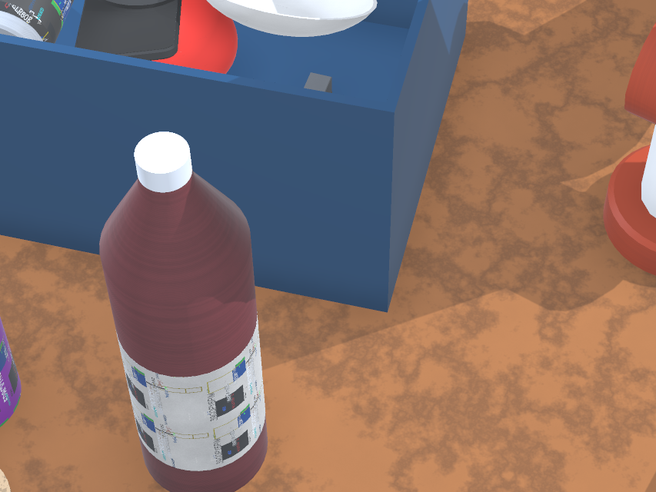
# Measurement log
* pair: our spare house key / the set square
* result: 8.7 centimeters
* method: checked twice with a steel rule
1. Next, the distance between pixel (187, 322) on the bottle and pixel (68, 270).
31.2 centimeters
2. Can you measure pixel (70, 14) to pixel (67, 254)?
26.1 centimeters
